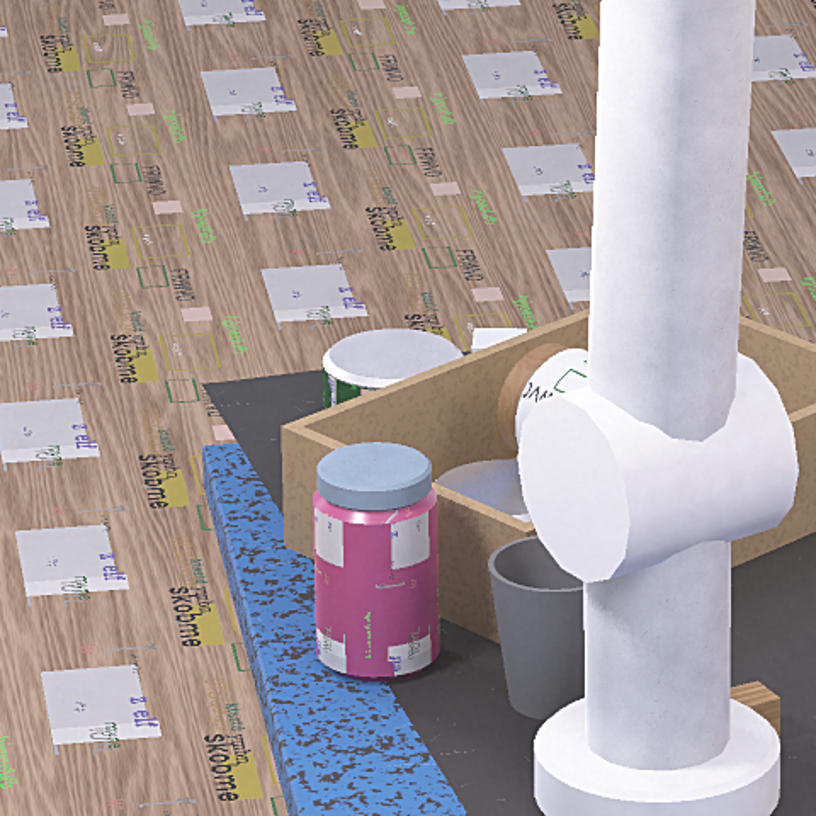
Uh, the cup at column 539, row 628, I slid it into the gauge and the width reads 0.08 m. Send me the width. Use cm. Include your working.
Physical span ~ 8.0 cm (from the question)
Answer: 8.0 cm
